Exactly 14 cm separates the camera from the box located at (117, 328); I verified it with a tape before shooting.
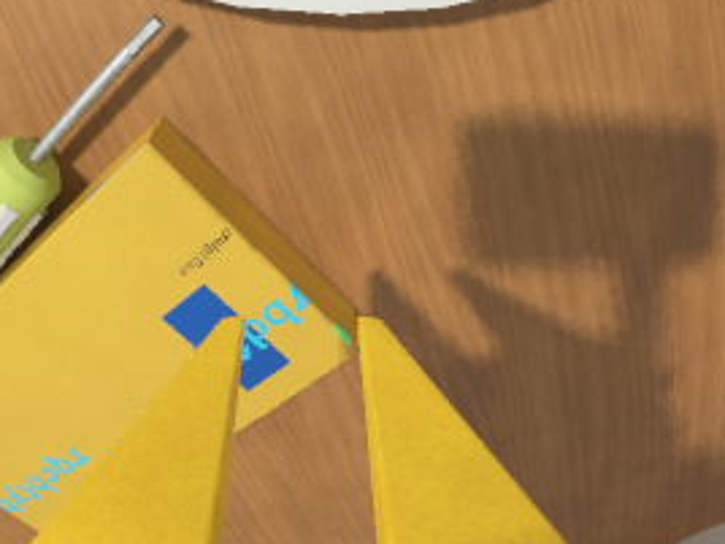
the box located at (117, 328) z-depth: 14 cm
